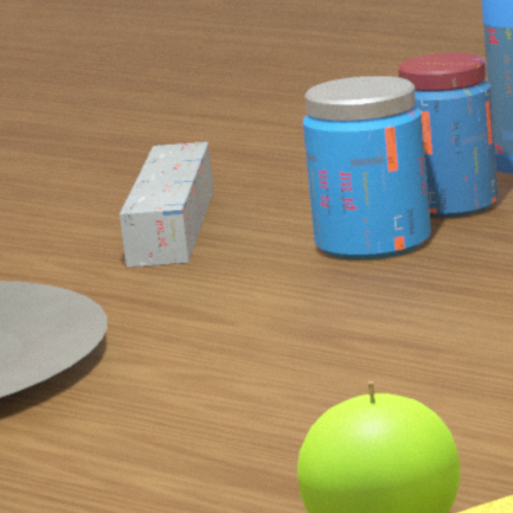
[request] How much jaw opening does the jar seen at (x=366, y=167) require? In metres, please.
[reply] about 0.08 meters
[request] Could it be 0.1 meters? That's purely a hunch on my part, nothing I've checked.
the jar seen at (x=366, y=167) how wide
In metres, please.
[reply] about 0.08 meters
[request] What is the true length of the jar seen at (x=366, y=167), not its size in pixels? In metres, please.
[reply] about 0.13 meters
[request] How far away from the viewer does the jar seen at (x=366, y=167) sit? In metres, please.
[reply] about 1.33 meters
